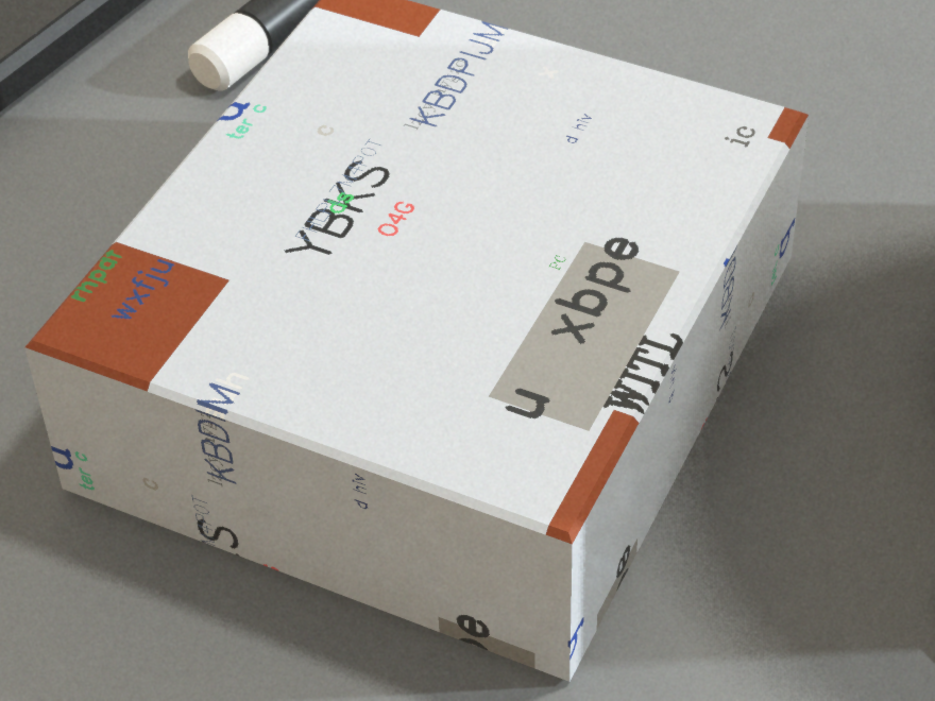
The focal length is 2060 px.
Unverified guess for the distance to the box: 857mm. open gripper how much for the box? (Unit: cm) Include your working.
Depth ≈ 26.4 cm
Edge pixels: (154, 194), (712, 407)
Size in pixels = √((712 - 154)² + (407 - 194)²) = 597 px
True size = depth · size in pixels / focal length = 26.4 · 597 / 2060 = 7.7 cm
